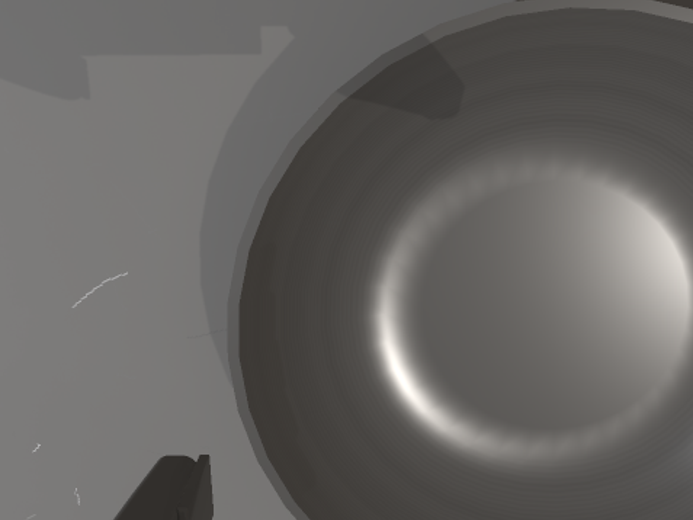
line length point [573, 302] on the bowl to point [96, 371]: 0.14 m.
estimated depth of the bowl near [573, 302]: 0.27 m.
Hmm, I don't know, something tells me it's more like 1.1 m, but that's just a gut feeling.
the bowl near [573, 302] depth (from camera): 0.27 m.
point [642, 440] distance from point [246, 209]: 0.13 m.
